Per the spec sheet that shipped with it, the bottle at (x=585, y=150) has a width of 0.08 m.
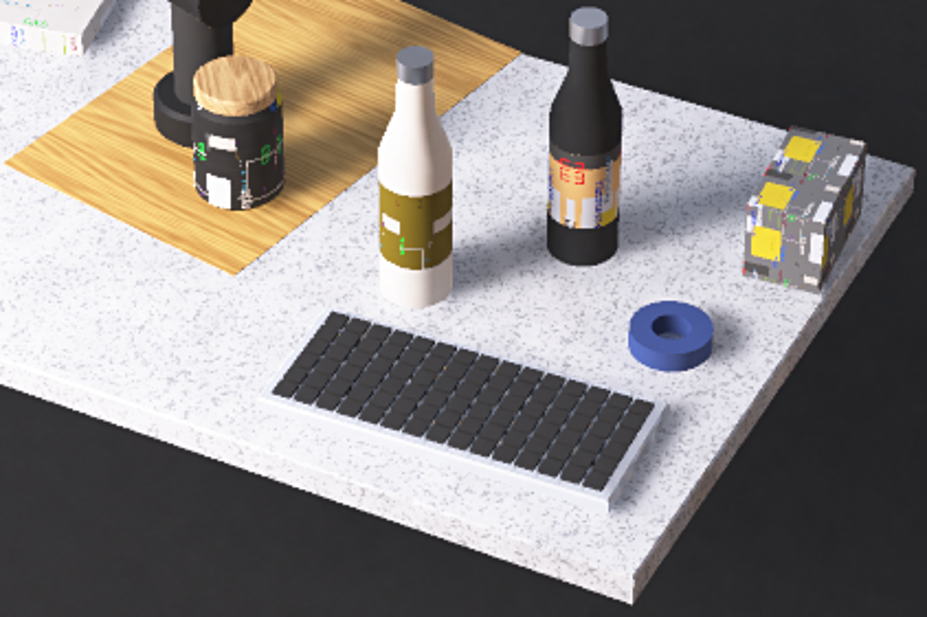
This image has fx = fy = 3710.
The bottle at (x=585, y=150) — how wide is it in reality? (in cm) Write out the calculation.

True span = 8.0 cm (as stated)
Answer: 8.0 cm
